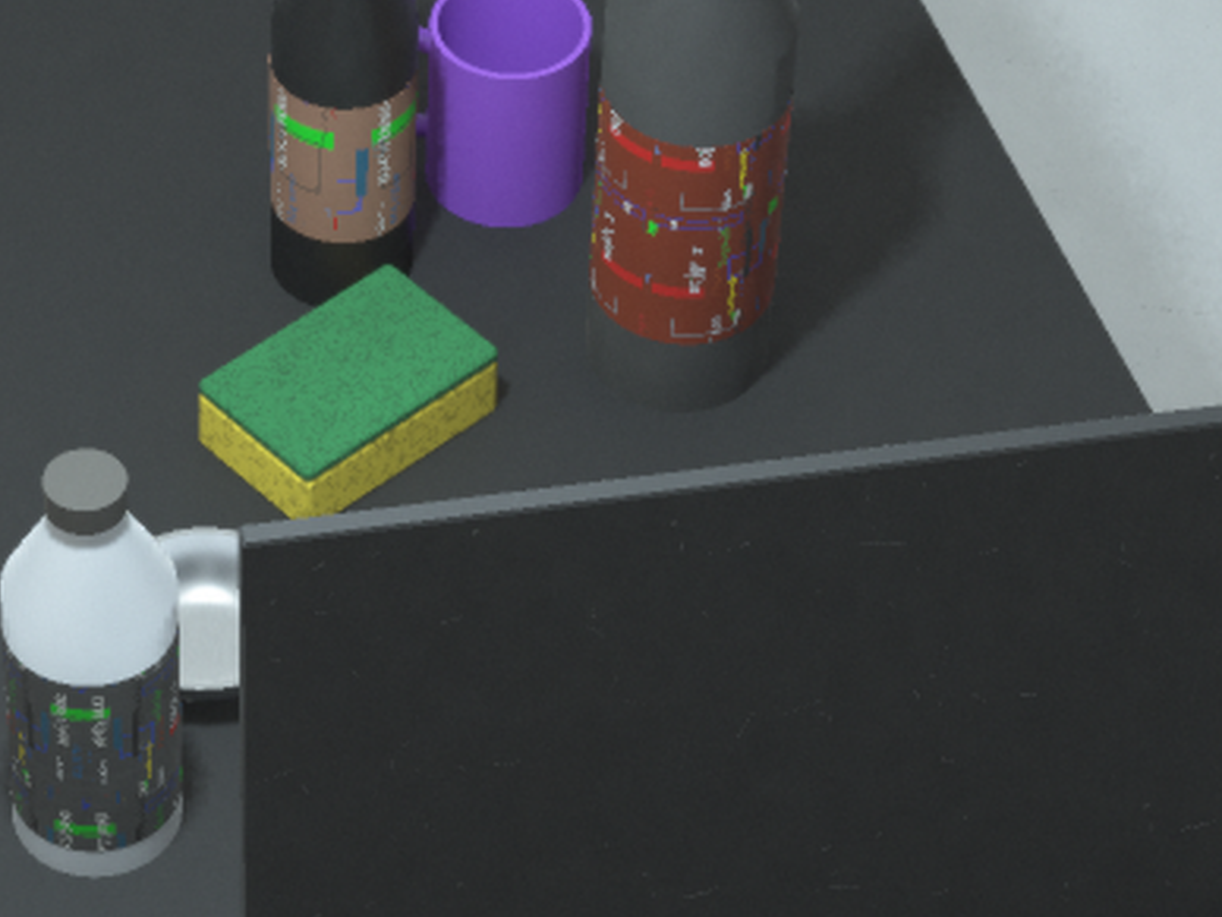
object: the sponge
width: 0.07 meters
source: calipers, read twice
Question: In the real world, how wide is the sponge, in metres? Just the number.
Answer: 0.07

